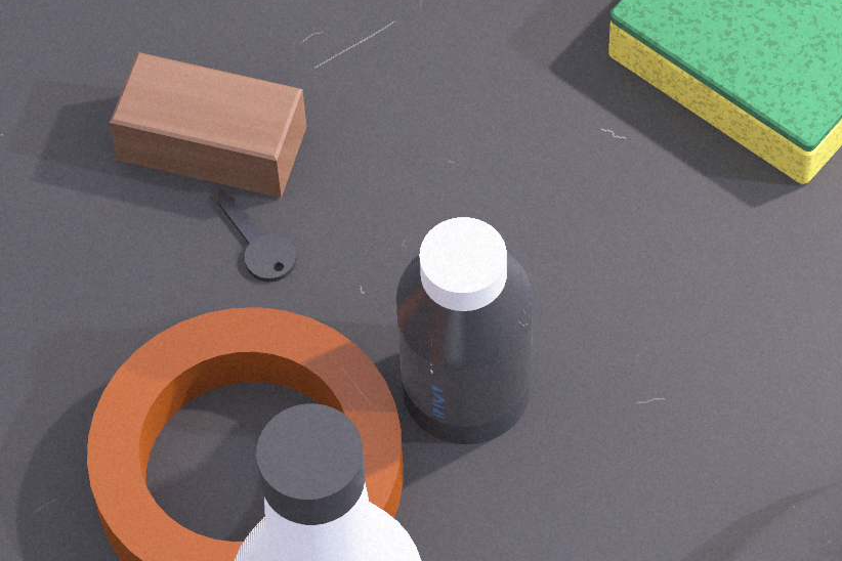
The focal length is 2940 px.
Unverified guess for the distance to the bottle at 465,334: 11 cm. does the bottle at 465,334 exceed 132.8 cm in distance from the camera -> No.
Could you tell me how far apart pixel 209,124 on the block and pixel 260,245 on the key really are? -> About 5 cm.
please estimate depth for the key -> About 112.5 cm.
